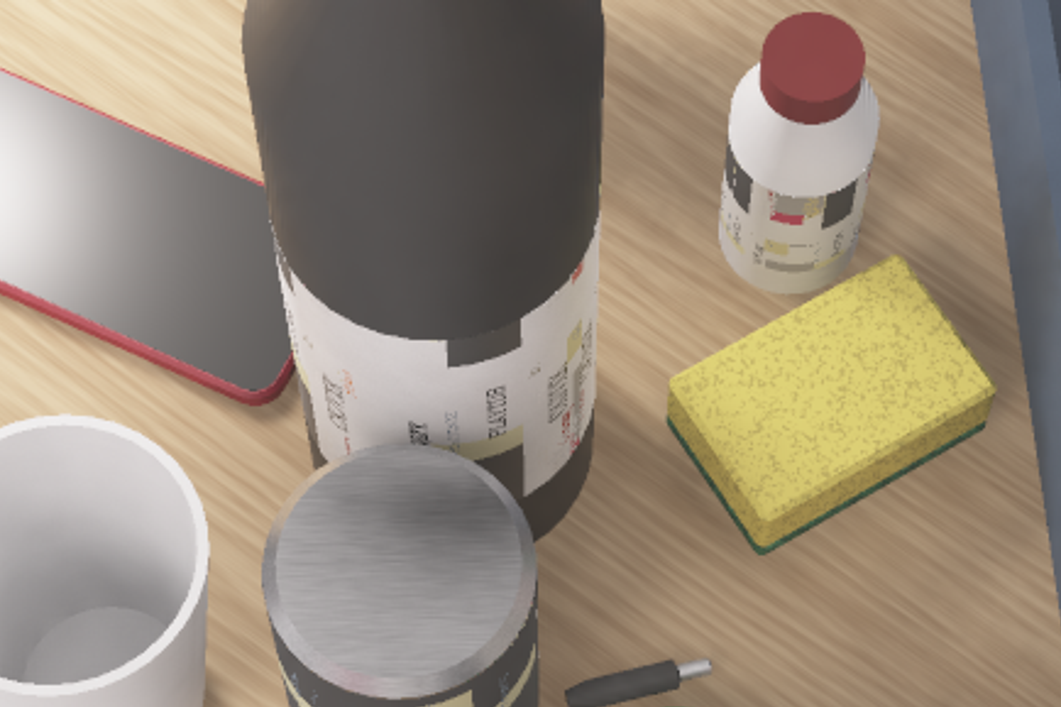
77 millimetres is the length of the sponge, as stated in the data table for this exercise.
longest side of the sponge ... 77 millimetres
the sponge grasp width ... 51 millimetres
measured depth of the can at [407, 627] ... 720 millimetres
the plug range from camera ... 809 millimetres
